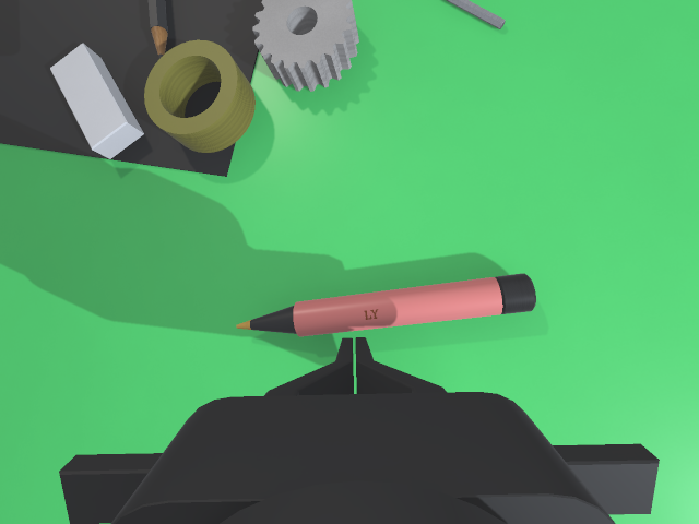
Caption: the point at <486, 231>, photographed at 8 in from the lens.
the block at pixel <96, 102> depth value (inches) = 9.6
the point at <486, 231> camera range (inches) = 8
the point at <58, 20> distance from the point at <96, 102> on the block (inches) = 4.5
